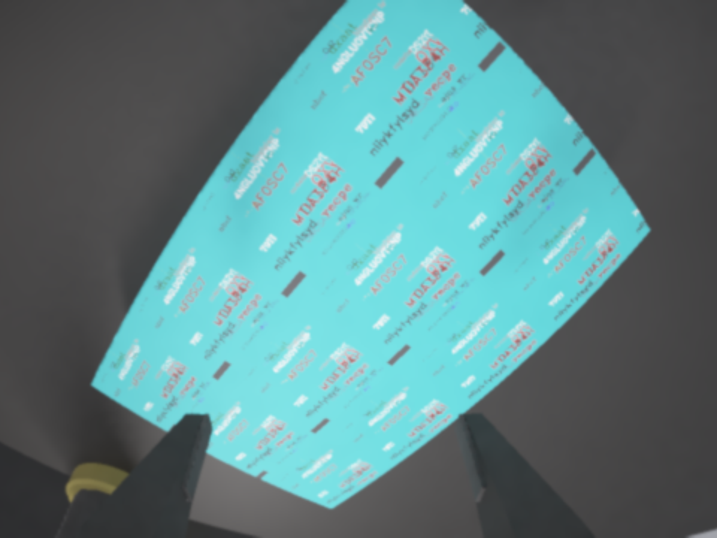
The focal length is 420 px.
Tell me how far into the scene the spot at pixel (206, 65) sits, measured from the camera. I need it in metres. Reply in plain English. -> It's 0.159 m away.
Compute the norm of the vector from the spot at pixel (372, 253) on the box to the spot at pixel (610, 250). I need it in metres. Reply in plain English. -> I'd say 0.1 m.
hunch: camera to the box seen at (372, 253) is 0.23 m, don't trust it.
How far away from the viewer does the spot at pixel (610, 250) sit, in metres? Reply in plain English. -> It's about 0.153 m away.
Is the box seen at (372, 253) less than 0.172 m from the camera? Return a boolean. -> True
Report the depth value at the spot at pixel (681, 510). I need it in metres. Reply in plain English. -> Looks like 0.406 m.
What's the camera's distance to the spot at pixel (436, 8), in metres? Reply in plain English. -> About 0.112 m.
